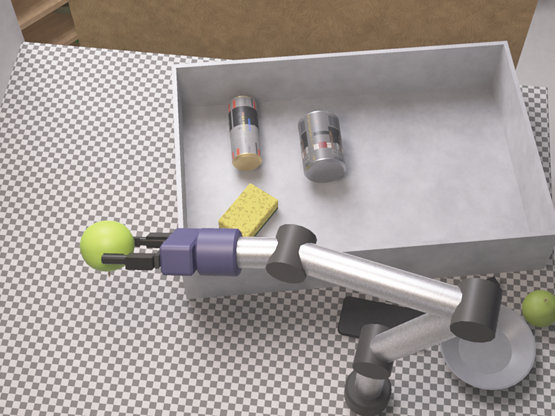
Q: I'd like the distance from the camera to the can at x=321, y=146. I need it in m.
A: Roughly 1.65 m.
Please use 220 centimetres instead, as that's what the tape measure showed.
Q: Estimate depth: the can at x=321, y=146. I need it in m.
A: 2.2 m.
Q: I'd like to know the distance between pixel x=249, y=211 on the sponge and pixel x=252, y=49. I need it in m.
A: Roughly 1.01 m.
